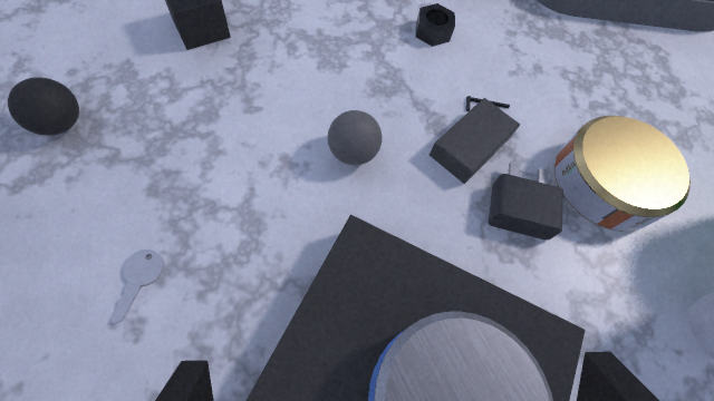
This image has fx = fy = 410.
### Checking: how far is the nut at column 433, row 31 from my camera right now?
0.357 m.

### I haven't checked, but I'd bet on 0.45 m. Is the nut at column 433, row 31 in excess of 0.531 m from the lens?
No.

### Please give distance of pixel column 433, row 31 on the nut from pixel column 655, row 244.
0.245 m.

